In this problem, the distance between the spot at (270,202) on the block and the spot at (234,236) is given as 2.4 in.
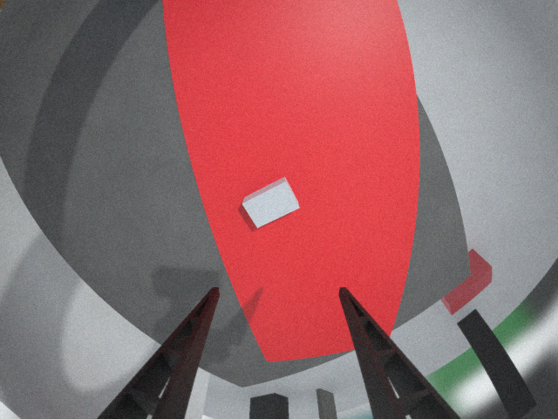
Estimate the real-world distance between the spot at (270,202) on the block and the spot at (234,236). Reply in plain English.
The Euclidean distance from the spot at (270,202) on the block to the spot at (234,236) measures 2.4 in.
